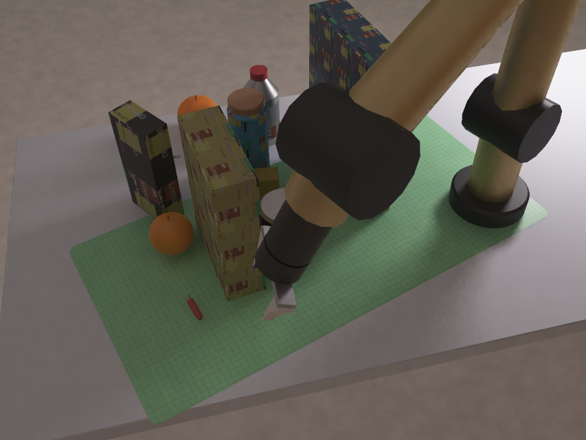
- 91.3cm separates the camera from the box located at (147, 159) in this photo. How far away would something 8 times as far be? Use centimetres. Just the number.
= 730.4
